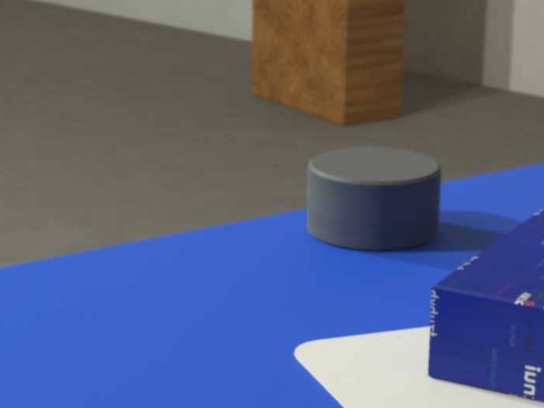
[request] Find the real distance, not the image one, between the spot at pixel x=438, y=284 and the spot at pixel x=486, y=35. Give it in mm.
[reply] About 3641mm
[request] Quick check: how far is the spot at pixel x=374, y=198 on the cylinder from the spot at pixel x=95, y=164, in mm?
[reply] About 2819mm
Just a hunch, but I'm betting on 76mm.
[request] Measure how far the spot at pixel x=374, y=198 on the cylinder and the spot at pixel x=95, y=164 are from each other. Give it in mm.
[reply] About 2819mm
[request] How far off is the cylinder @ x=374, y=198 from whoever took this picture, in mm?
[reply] About 563mm
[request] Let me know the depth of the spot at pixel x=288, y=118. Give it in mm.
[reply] About 3737mm
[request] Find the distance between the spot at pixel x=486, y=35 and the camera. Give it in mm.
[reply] About 4041mm
